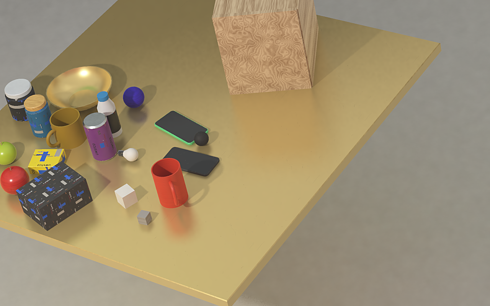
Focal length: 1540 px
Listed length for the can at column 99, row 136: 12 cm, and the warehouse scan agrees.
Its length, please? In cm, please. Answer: 12 cm
